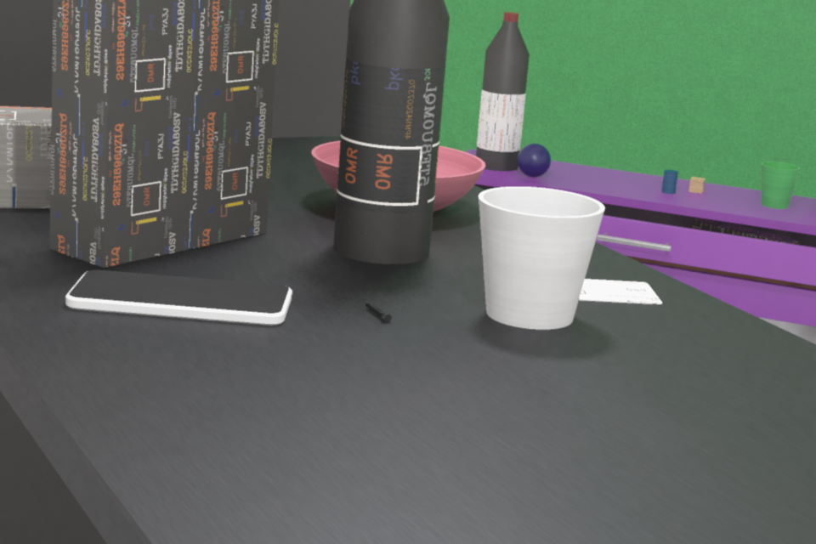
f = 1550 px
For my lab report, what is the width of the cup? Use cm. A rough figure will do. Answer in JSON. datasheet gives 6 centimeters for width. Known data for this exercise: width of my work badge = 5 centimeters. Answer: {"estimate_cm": 6}
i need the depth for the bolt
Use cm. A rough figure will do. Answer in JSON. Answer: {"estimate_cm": 87}
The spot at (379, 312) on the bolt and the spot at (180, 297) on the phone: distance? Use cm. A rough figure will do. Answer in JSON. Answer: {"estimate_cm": 11}
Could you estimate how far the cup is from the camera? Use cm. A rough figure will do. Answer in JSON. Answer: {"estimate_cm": 86}
